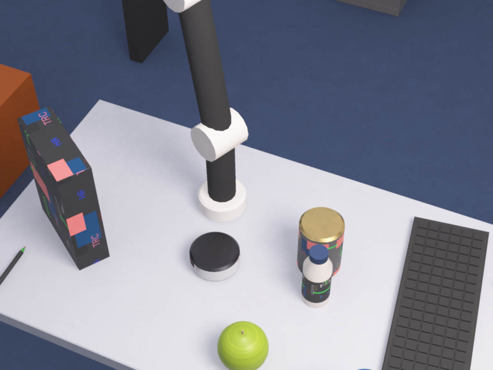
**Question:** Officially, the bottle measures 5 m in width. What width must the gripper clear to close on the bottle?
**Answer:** I think there's been a mix-up: it looks like 5 cm, not 5 m.

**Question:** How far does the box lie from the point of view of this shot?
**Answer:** Depth: 134 cm.

